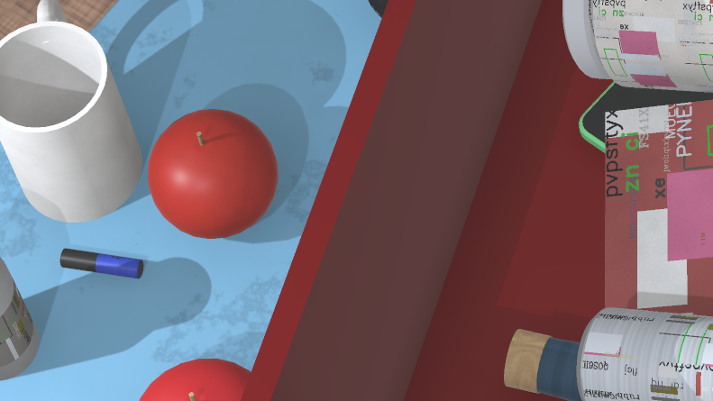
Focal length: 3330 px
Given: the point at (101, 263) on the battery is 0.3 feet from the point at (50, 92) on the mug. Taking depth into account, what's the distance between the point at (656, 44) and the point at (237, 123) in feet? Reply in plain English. It comes to 0.7 feet.
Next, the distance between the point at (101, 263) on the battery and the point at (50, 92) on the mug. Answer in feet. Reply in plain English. That's given as 0.3 feet.
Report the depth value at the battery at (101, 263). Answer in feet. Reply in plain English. Depth: 5.3 feet.
